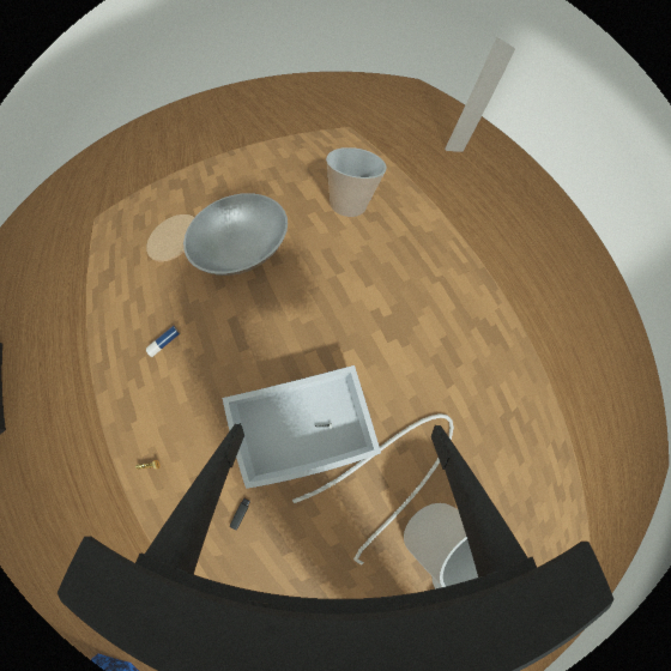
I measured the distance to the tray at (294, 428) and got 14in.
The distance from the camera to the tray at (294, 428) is 14in.
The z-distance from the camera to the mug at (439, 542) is 9.1in.
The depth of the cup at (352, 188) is 16.3in.
